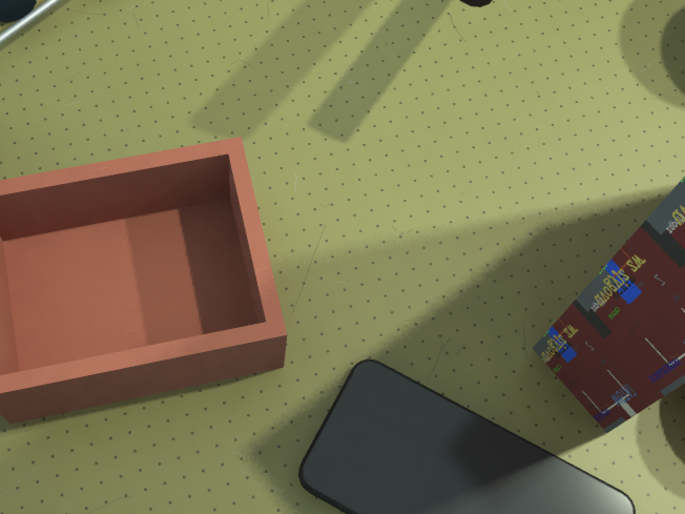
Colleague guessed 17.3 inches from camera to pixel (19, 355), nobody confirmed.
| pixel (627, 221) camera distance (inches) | 21.6 |
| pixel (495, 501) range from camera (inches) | 18.9 |
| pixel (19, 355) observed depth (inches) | 19.3 |
